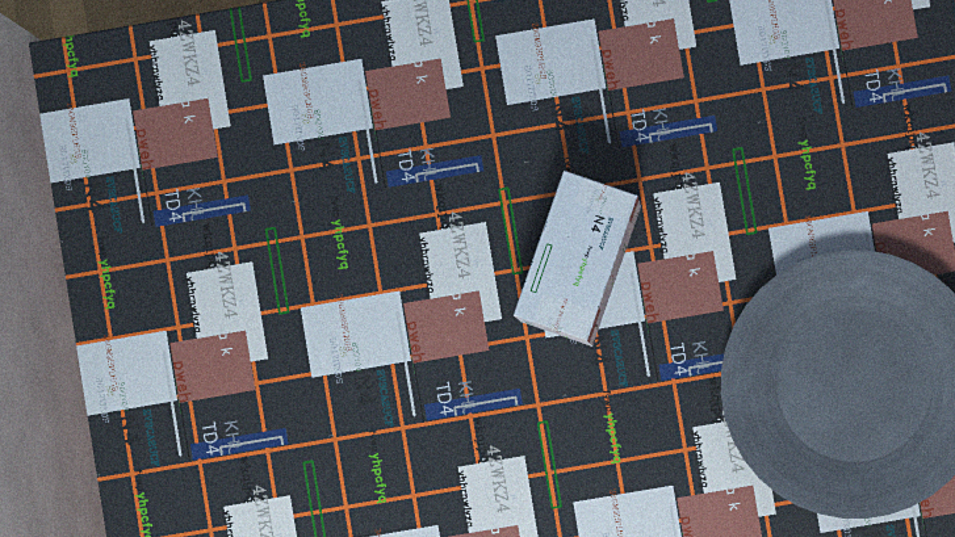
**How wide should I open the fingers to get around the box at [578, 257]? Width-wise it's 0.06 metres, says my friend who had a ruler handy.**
0.06 metres

